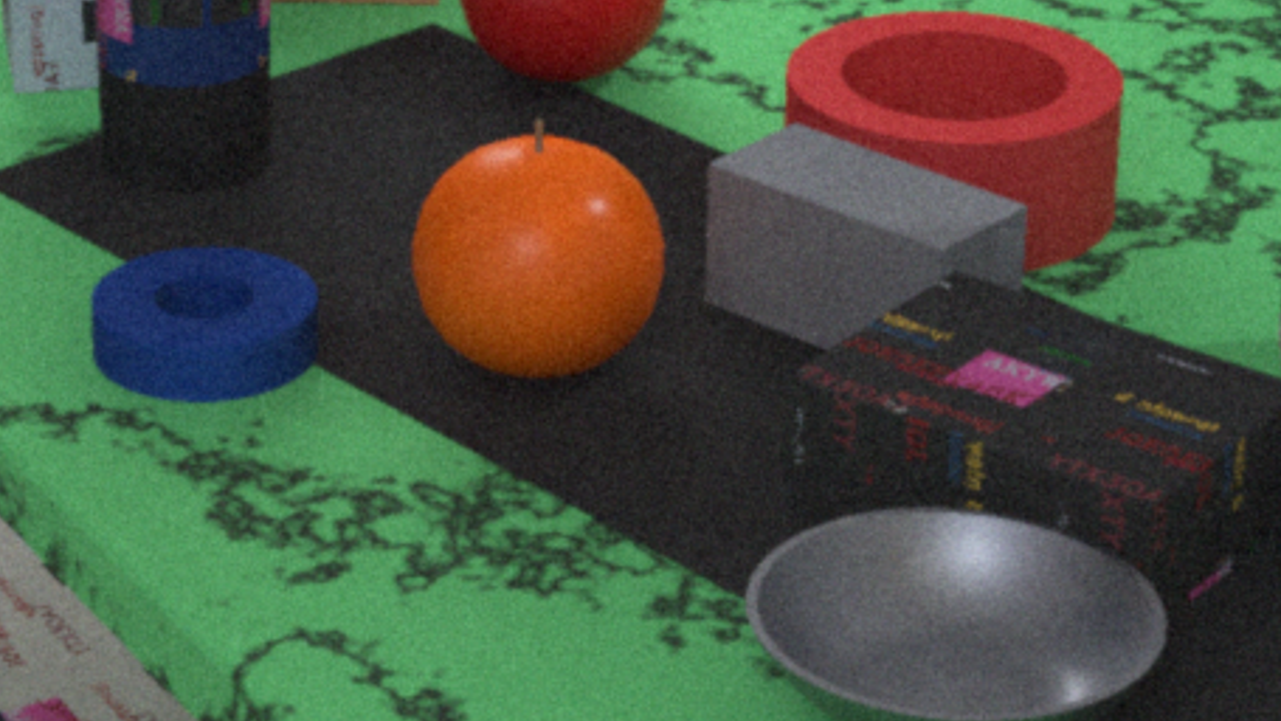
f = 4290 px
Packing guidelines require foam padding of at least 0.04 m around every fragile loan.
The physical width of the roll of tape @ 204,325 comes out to 0.07 m.
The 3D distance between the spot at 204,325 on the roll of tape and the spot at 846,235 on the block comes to 0.2 m.
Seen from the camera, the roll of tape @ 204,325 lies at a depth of 1.34 m.
